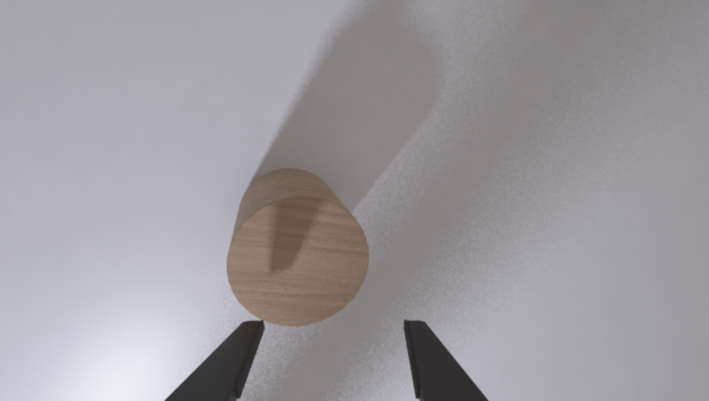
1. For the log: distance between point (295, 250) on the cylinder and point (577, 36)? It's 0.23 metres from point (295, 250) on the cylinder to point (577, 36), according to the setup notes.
0.23 metres
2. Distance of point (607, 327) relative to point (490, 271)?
~0.143 metres
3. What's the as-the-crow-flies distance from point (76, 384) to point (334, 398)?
~0.161 metres
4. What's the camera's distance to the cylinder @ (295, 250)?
~0.147 metres
